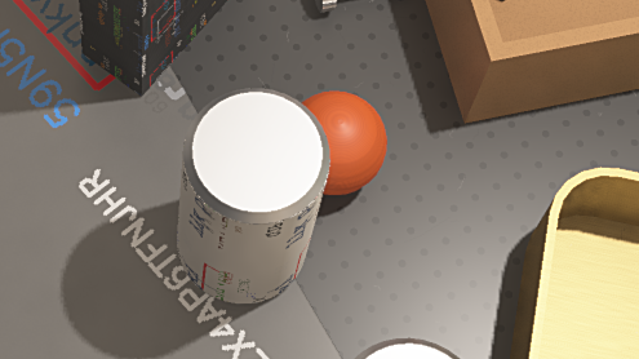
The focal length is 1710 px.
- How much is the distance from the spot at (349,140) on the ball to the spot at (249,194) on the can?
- about 10.6 cm
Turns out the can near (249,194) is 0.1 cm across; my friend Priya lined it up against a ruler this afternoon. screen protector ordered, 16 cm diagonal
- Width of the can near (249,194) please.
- That 0.1 cm doesn't fit this picture. I'd estimate 6.4 cm.
